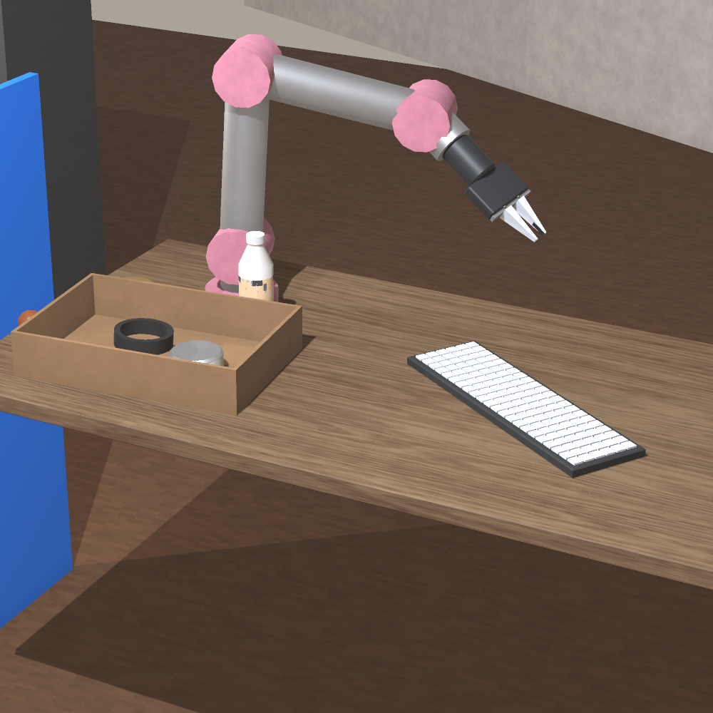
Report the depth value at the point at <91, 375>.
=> 2.7 meters
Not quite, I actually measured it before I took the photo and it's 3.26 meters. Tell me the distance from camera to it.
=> 3.26 meters
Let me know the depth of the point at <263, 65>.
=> 3.36 meters
